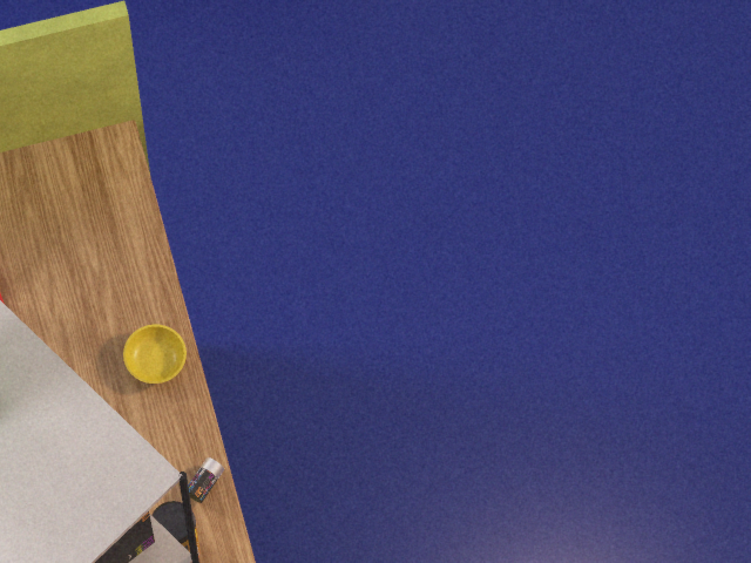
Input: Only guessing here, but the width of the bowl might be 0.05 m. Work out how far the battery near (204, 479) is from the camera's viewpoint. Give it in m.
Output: 2.92 m.
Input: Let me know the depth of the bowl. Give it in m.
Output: 3 m.
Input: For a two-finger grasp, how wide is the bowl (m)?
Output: 0.08 m.
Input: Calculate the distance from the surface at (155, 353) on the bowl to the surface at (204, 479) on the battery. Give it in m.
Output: 0.18 m.
